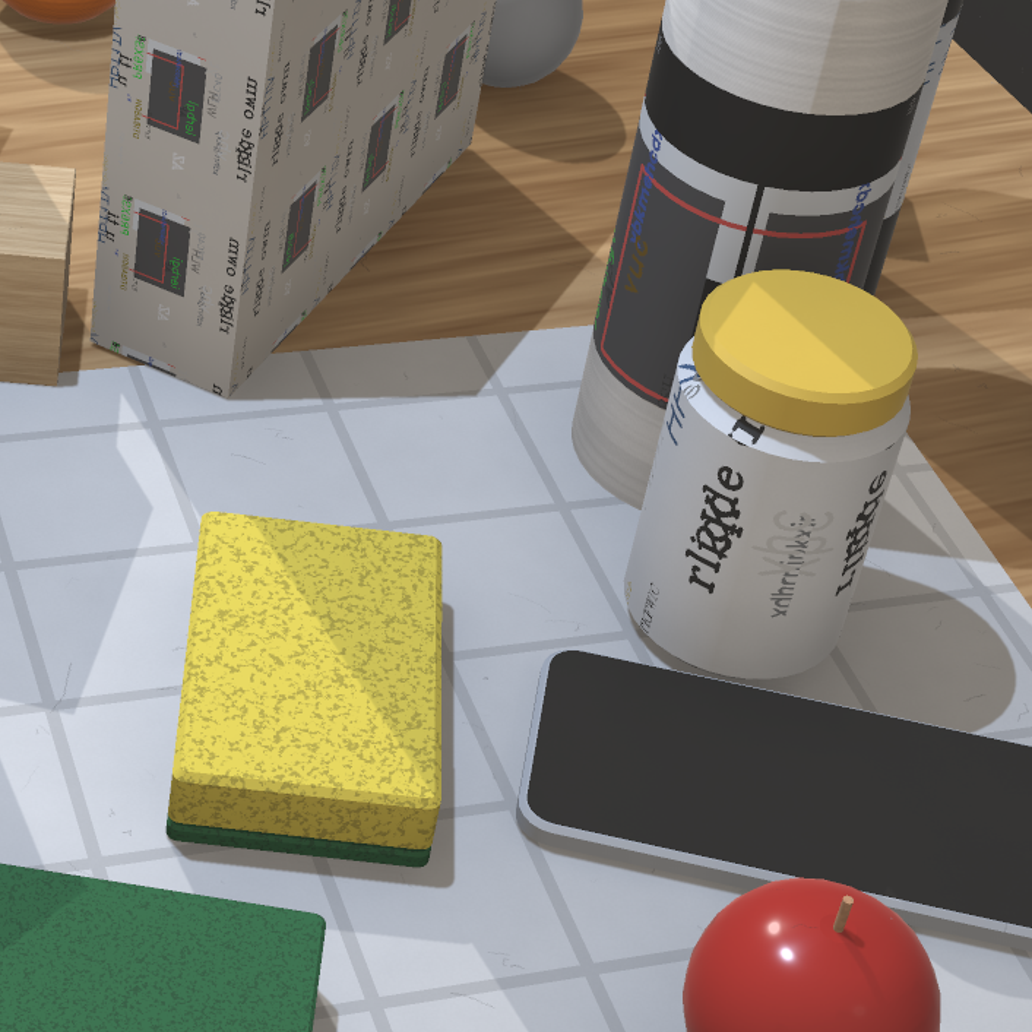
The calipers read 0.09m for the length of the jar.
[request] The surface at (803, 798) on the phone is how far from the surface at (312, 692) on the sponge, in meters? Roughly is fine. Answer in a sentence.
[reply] The distance from the surface at (312, 692) on the sponge to the surface at (803, 798) on the phone is 0.11m.
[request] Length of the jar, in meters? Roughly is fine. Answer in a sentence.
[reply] The overall length of the jar works out to 0.09m.
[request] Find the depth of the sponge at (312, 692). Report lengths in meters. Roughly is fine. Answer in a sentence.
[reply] The range from the camera to the sponge at (312, 692) is 0.54m.
